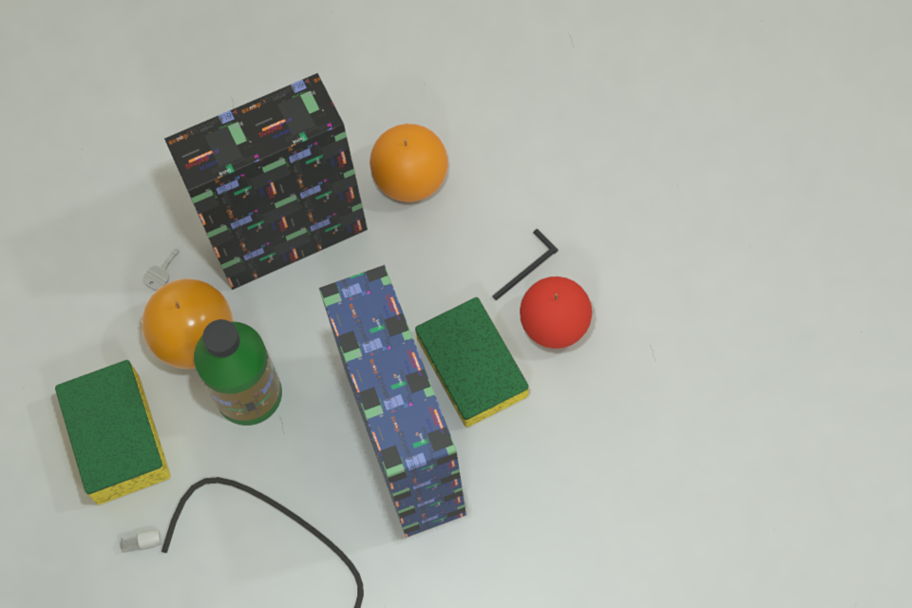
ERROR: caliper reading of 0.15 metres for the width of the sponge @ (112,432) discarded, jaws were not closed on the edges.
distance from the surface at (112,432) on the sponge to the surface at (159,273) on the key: 0.18 metres.
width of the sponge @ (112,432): 0.08 metres.
